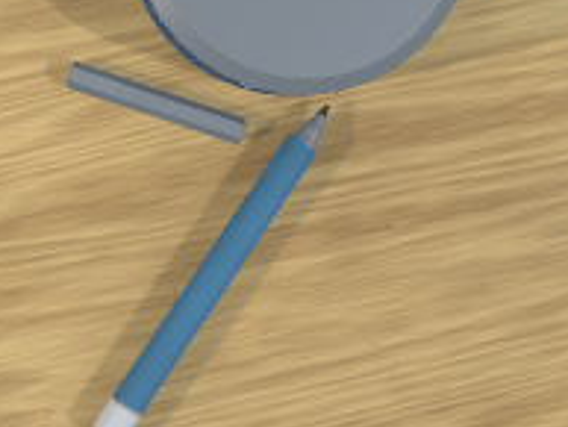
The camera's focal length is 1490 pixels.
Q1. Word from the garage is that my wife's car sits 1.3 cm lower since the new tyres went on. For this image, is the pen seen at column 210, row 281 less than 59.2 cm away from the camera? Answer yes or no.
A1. yes

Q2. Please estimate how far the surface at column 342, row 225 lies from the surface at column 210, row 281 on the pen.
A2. 4 cm

